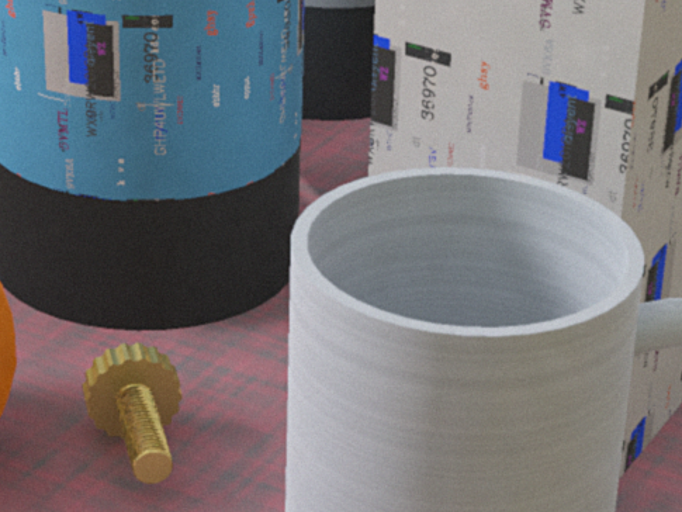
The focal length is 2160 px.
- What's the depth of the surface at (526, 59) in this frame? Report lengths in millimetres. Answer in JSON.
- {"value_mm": 481}
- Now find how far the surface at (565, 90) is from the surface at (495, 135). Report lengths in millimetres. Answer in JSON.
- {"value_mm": 22}
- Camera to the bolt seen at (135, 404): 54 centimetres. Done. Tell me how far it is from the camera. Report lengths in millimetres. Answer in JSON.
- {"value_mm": 540}
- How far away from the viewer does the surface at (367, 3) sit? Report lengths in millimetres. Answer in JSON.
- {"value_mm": 712}
